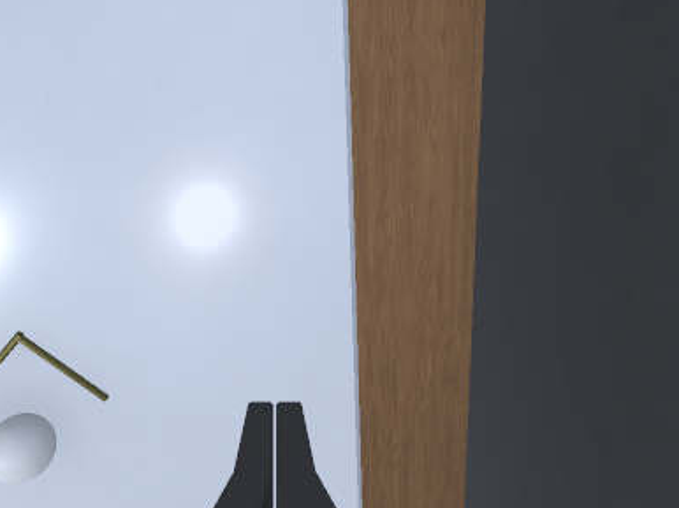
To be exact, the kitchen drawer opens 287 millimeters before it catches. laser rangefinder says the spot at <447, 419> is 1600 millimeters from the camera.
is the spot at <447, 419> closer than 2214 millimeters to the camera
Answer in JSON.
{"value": true}
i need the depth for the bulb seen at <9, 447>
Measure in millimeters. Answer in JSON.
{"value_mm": 255}
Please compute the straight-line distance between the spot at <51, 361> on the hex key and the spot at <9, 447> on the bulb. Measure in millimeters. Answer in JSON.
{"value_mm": 42}
